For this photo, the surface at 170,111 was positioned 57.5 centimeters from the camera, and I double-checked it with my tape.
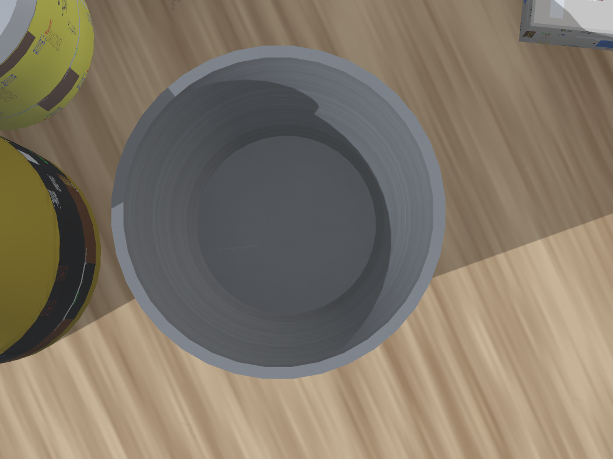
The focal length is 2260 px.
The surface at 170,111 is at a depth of 57.5 centimeters.
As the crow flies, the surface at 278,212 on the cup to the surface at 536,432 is 10 centimeters.
